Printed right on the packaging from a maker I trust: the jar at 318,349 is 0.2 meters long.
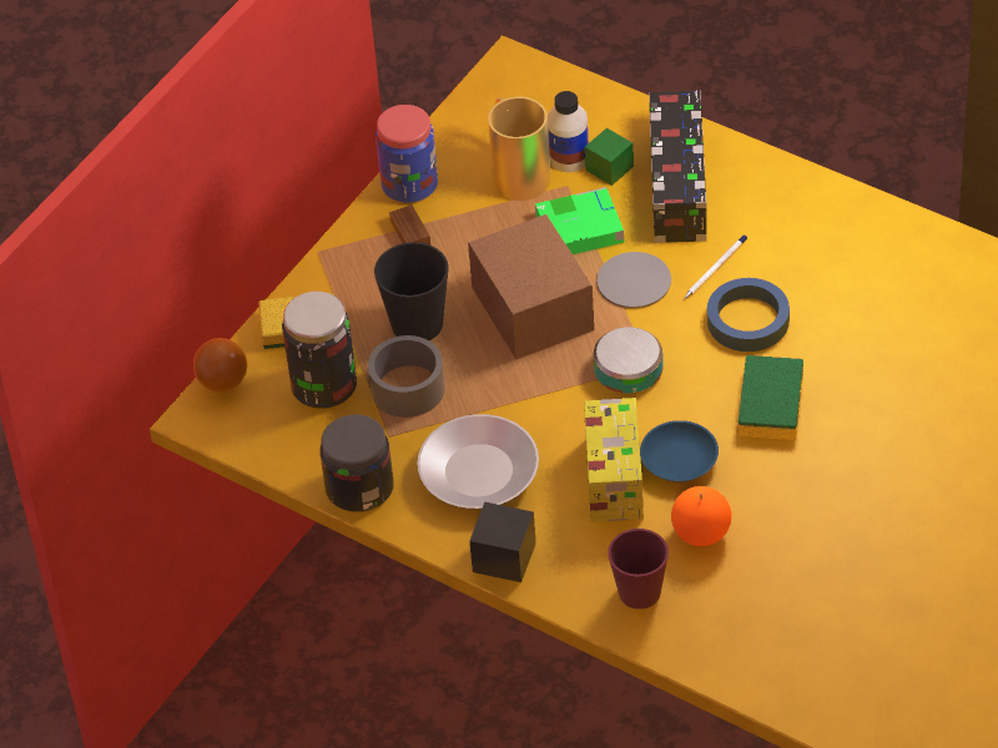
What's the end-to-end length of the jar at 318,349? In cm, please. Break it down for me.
Real span ≈ 20.0 cm (your figure)
There's nothing to calculate: the length is 20.0 cm.
